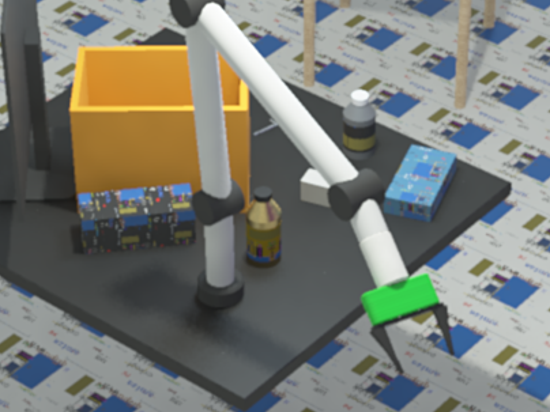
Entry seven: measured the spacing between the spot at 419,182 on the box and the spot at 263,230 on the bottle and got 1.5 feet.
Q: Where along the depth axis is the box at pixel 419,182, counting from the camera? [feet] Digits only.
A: 16.8
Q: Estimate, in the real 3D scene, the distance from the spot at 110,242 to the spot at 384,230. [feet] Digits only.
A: 2.9
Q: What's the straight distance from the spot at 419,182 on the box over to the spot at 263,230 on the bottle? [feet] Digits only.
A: 1.5
